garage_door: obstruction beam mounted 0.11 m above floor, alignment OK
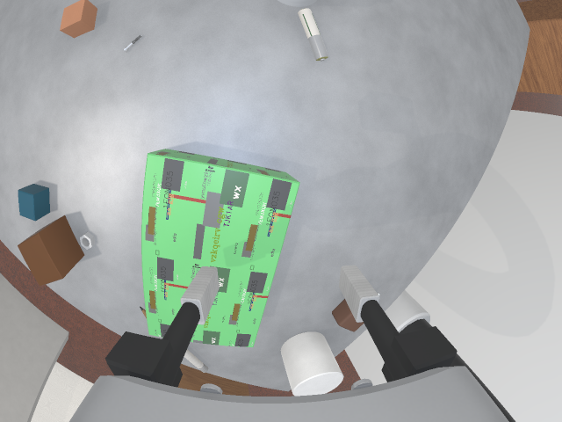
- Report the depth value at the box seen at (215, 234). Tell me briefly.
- Depth: 0.136 m.
